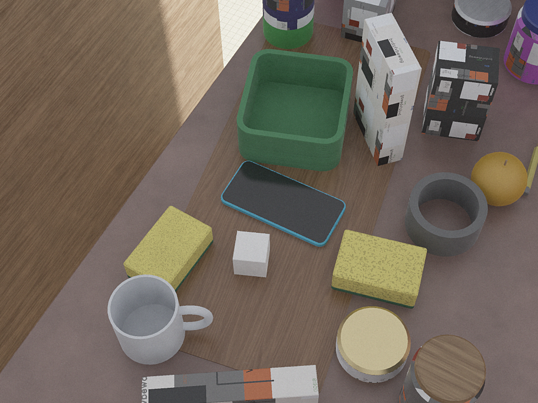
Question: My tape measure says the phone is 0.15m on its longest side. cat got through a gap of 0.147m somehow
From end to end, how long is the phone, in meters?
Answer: It's 0.15m.

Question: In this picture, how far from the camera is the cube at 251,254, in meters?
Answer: The depth is 0.971m.

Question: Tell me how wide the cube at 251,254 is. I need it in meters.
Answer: 0.042m

